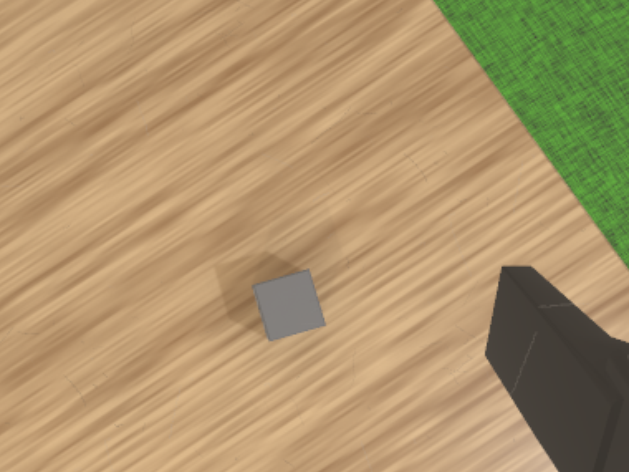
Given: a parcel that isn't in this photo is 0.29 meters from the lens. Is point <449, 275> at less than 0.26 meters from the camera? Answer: No.
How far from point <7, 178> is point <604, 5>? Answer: The vector from point <604, 5> to point <7, 178> has a length of 1.3 meters.
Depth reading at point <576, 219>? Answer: The distance from the camera to point <576, 219> is 0.39 meters.
